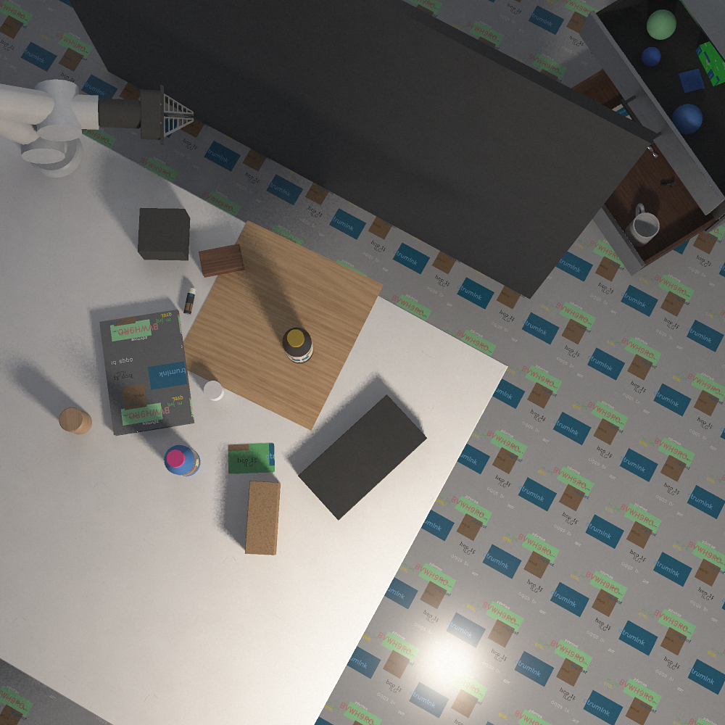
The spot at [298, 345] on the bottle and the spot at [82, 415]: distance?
42 centimeters
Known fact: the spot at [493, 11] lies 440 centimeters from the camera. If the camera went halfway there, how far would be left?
220 centimeters
